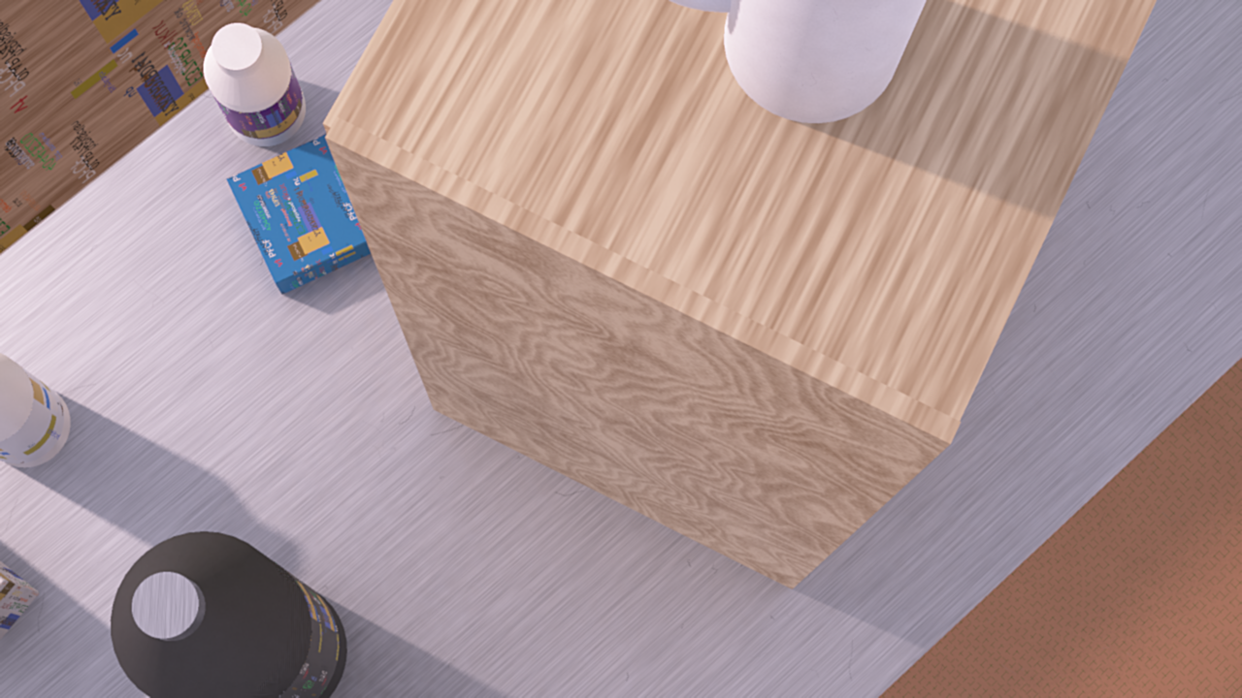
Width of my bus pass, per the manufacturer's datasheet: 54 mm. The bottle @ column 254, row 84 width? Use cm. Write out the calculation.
Distance ≈ 114.5 cm
Opposite edges: (217, 102), (290, 66)
Apparent size = √((290 - 217)² + (102 - 66)²) = 81 px
Focal length ≈ 1850 px
Physical size = distance × apparent size / focal length = 114.5 × 81 / 1850 = 5.0 cm
